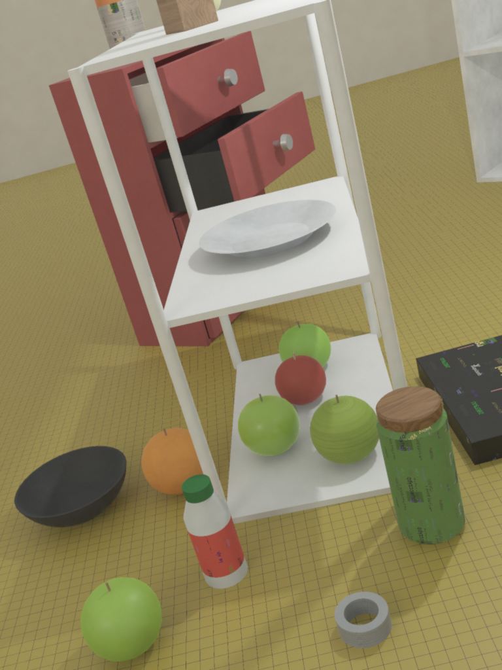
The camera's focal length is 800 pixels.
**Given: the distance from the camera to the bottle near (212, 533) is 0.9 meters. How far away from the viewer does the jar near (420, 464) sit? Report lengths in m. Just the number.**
0.856

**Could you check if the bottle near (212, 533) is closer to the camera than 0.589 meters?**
no

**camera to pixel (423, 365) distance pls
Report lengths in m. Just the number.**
1.205

